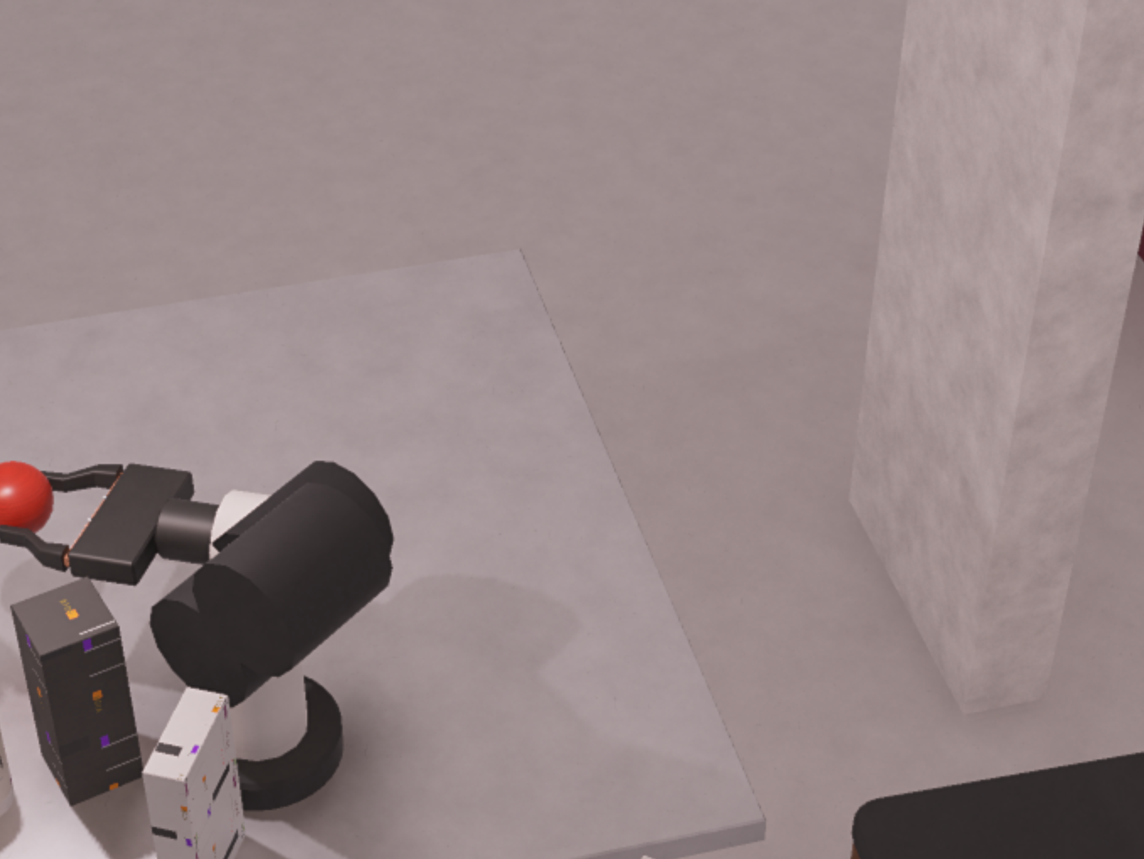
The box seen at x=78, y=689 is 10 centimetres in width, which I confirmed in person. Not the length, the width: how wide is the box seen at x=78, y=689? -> 10 centimetres
